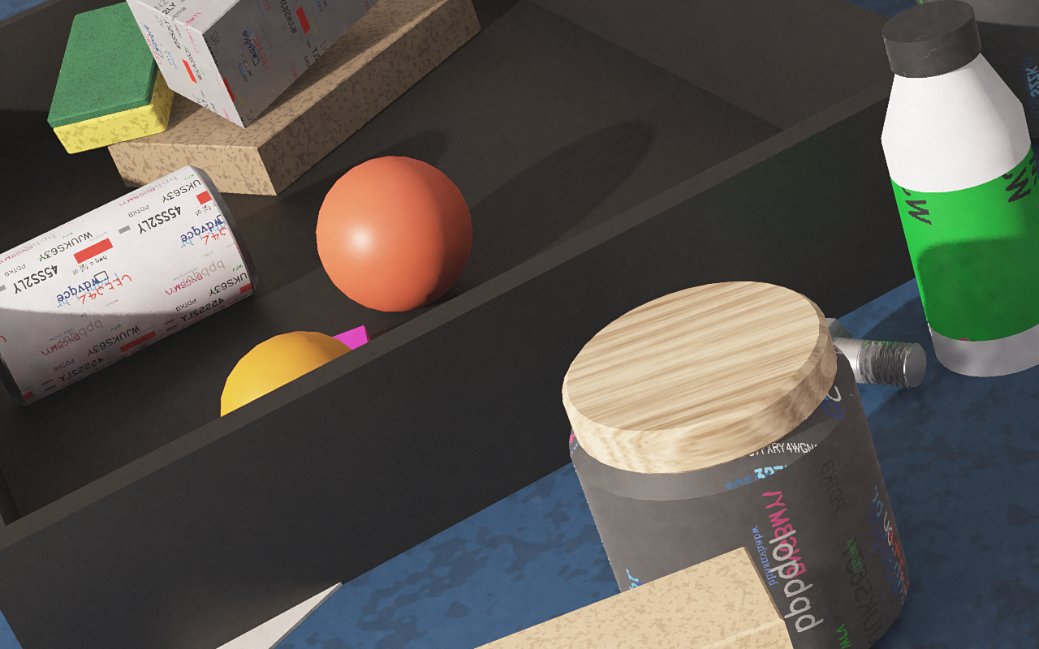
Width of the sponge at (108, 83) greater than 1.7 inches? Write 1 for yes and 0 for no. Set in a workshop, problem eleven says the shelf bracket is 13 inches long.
1

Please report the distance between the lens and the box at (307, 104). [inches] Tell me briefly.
Roughly 40.7 inches from the viewpoint.

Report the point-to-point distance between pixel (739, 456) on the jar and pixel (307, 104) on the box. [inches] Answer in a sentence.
That's roughly 21.2 inches.

